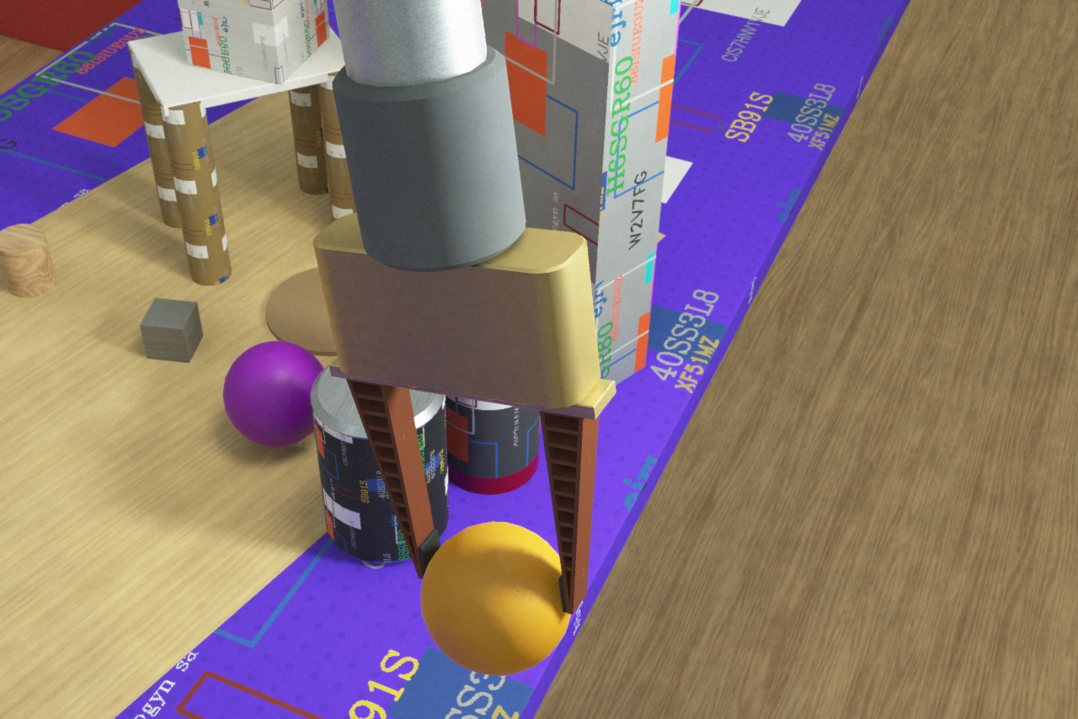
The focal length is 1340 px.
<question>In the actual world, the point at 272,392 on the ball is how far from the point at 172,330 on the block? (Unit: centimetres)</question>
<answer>12.7 cm</answer>
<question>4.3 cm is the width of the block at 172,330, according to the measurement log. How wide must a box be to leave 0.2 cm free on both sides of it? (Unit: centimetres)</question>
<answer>4.7 cm</answer>
